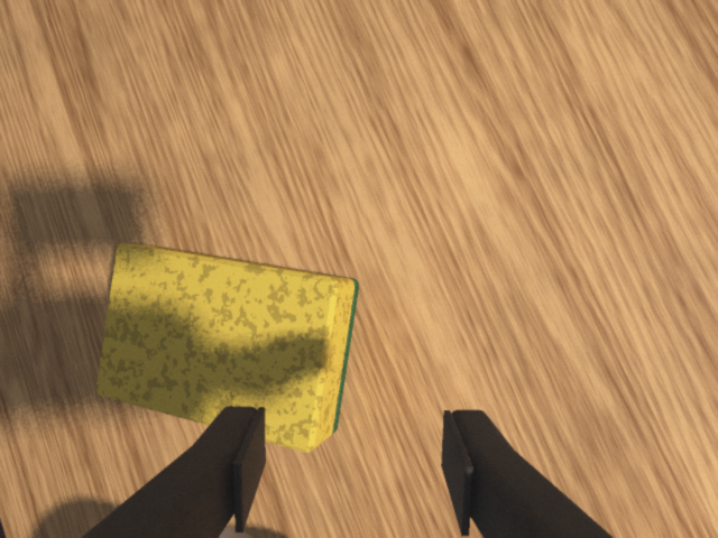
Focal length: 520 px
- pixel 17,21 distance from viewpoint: 31cm
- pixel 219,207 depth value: 27cm
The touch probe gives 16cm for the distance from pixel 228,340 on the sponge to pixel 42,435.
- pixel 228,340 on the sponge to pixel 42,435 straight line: 16cm
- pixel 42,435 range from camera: 30cm
